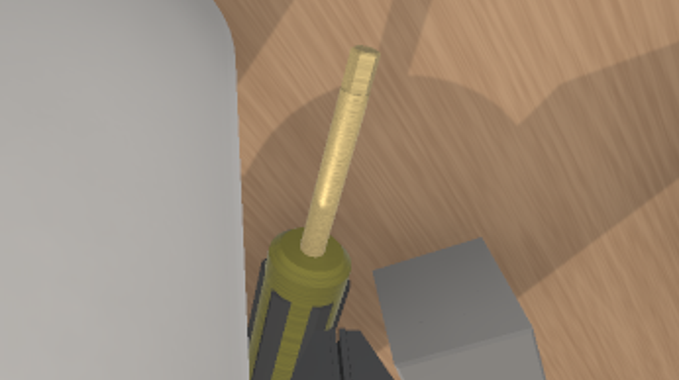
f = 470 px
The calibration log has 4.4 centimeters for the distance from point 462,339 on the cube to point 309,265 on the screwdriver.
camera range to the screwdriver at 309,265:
13.3 centimeters
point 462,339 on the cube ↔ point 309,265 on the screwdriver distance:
4.4 centimeters
